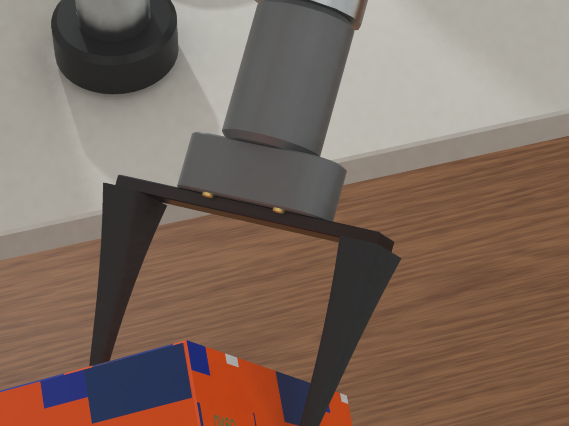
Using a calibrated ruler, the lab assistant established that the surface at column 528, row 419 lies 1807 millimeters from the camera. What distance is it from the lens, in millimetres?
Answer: 1807 millimeters
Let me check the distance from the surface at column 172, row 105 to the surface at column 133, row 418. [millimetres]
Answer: 522 millimeters
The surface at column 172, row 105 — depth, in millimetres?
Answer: 1168 millimeters
